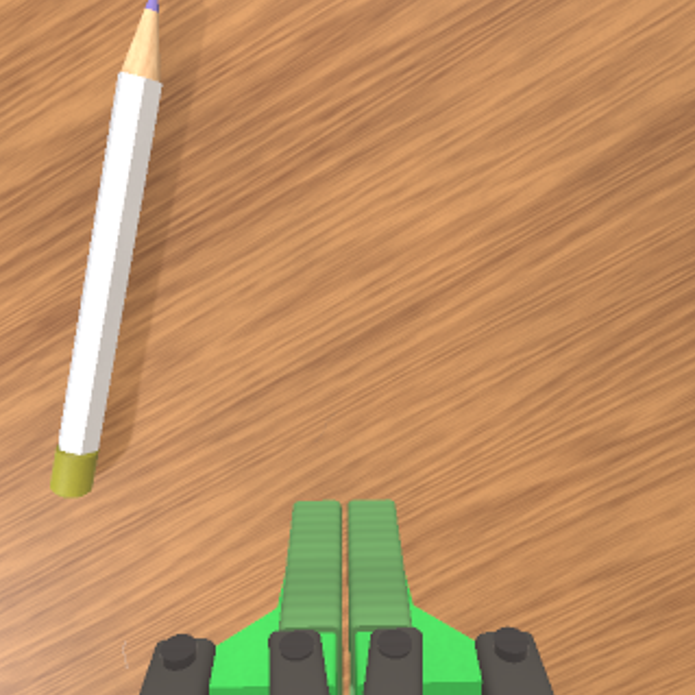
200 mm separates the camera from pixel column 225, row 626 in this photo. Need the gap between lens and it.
200 mm
